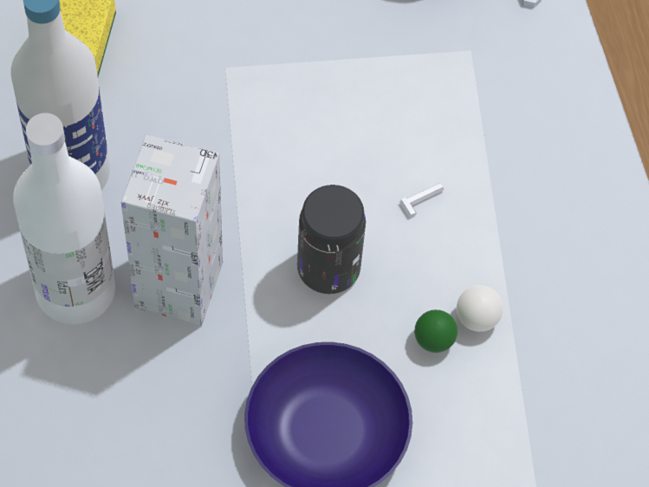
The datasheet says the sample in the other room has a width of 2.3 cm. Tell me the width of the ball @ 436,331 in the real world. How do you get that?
Depth ≈ 178.1 cm
Opposite edges: (414, 331), (457, 331)
Span in the image = 457 - 414 = 43 px
Focal length ≈ 1950 px
Real span = depth · span in the image / focal length = 178.1 · 43 / 1950 = 3.9 cm
